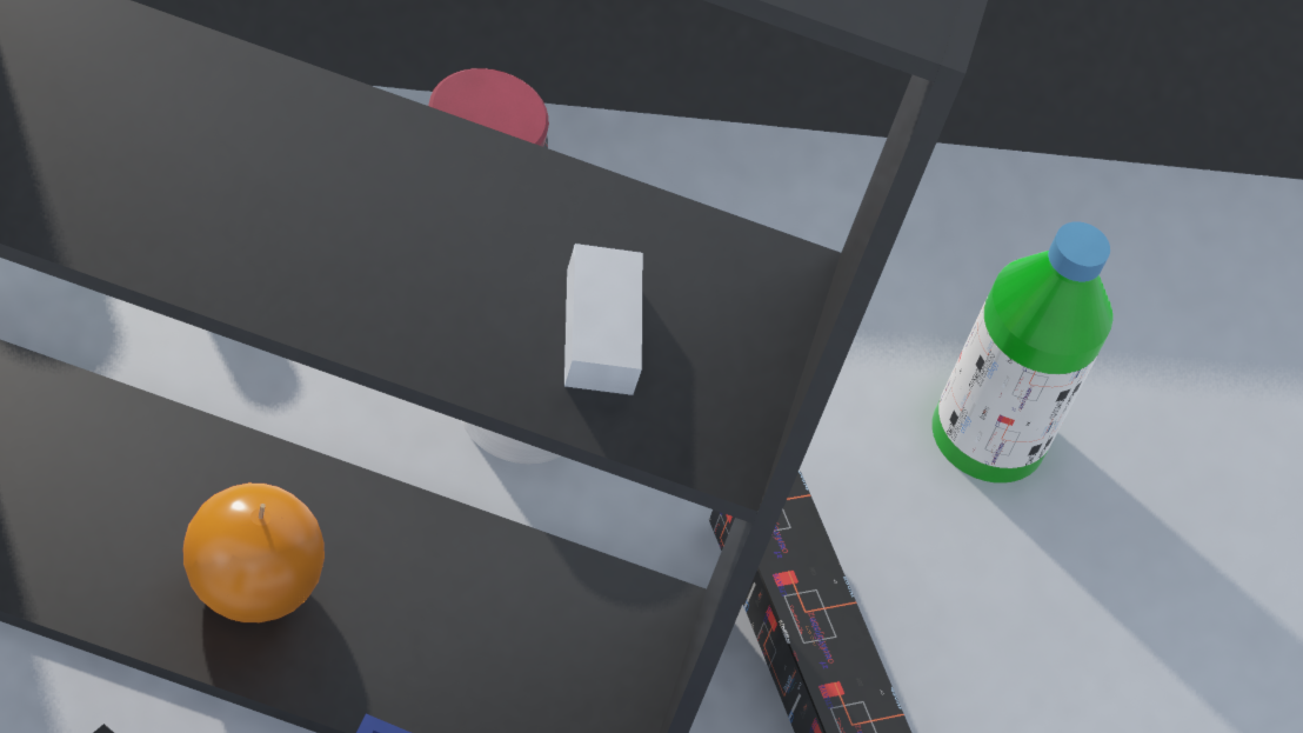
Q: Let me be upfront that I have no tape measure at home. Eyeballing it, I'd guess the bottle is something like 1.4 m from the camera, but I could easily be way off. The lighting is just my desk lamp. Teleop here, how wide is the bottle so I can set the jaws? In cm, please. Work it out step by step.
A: Depth ~ 171.8 cm
Edge pixels: (975, 323), (1084, 377)
Apparent size = sqrt((1084 - 975)**2 + (377 - 323)**2) = 122 px
Focal length ~ 3180 px
Actual size = depth * apparent size / focal length = 171.8 * 122 / 3180 = 6.6 cm
